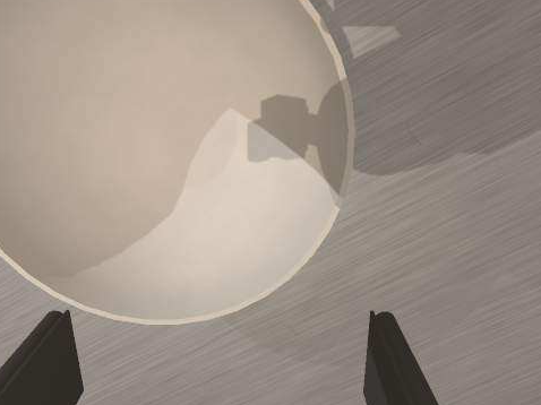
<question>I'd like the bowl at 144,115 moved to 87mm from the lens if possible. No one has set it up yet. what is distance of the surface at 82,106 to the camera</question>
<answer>about 216mm</answer>
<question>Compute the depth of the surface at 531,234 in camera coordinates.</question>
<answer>about 258mm</answer>
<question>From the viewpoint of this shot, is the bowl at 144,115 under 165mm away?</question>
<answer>no</answer>
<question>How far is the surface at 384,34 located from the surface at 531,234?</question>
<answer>about 161mm</answer>
